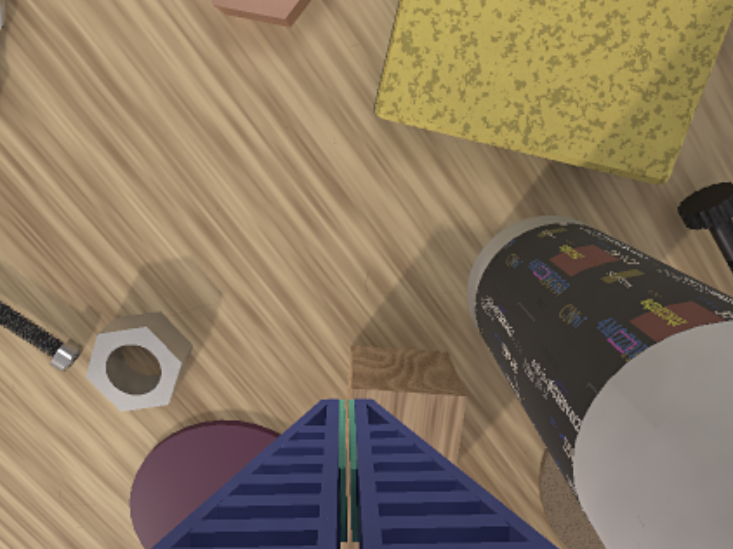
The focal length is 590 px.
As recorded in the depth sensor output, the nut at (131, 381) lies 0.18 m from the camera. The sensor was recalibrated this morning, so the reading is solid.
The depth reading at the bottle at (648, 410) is 0.083 m.
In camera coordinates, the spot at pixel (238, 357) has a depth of 0.186 m.
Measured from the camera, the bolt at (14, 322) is 0.173 m away.
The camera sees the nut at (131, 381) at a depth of 0.18 m.
